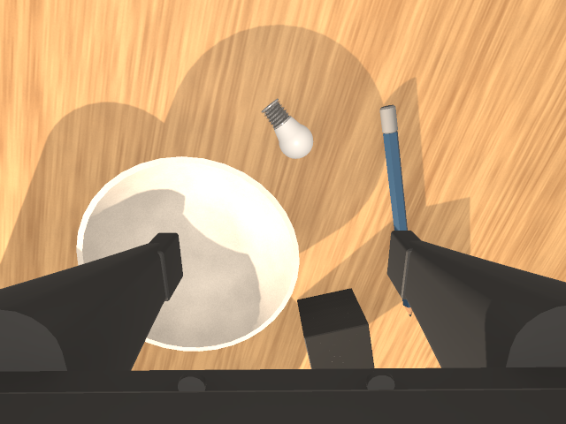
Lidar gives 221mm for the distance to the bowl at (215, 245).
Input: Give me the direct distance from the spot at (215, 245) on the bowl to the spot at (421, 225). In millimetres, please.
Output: 143mm.
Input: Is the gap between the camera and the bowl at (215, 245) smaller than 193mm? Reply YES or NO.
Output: NO.
